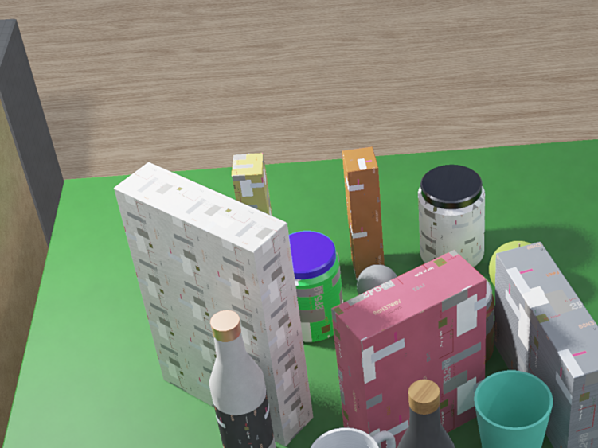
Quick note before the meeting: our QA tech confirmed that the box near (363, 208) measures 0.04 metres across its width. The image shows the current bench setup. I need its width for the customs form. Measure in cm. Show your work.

Real size ~ 4.0 cm (your figure)
Answer: 4.0 cm
